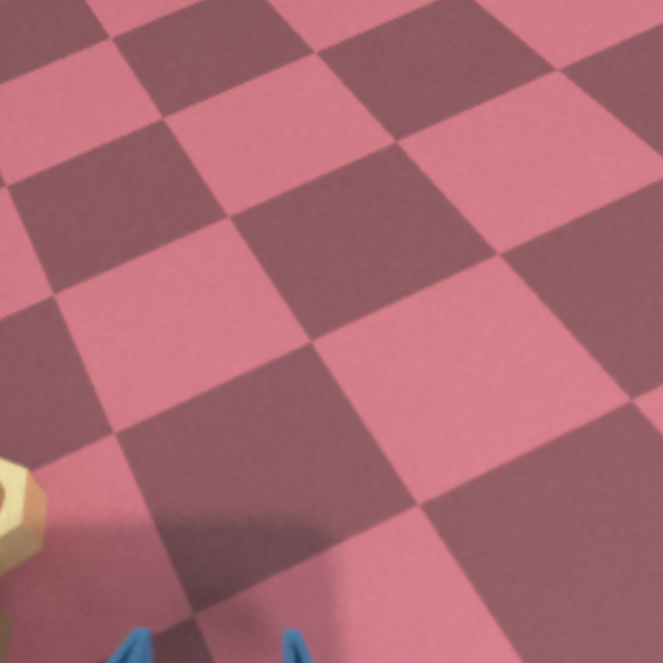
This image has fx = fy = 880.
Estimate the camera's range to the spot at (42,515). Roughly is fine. 6 in
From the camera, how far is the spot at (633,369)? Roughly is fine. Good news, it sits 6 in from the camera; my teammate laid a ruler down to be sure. 6 in
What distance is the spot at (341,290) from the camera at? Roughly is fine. 7 in
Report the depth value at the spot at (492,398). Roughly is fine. 6 in
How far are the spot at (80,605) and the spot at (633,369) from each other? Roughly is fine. 4 in
